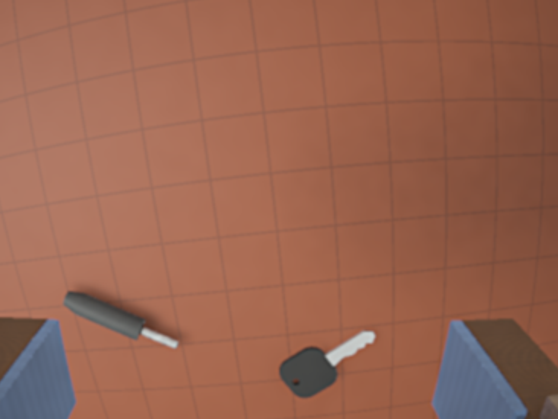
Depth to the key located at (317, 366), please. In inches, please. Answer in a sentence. It's roughly 8.4 inches from the lens.
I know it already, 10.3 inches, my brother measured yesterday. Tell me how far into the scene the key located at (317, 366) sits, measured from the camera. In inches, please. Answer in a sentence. It's 10.3 inches away.
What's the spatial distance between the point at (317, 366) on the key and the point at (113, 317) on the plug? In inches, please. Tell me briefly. Straight line: 4.7 inches.
